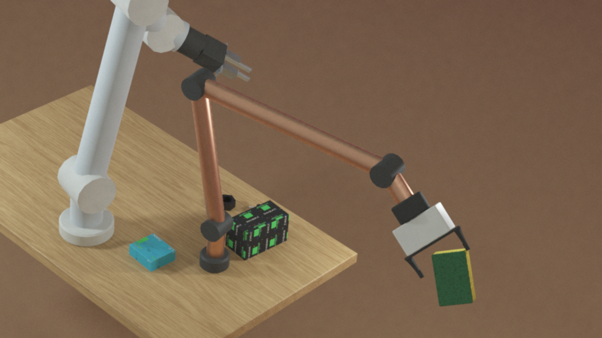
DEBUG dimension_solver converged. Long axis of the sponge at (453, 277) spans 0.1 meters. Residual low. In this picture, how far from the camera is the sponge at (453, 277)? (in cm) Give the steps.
True span = 10.0 cm (given)
Opposite edges: (449, 250), (457, 304)
Apparent span = √((457 − 449)² + (304 − 250)²) = 55 px
Focal length ≈ 1390 px
Distance = focal length × true span ÷ apparent span = 1390 × 10.0 ÷ 55 = 252.7 cm
